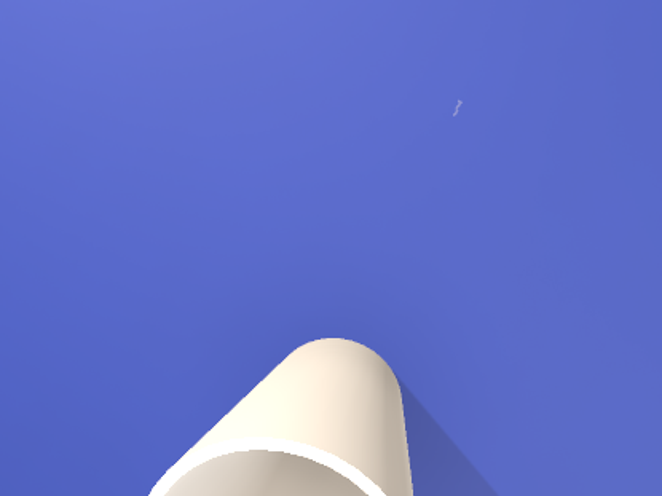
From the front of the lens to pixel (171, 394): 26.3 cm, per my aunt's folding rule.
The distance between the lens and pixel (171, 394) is 26.3 cm.
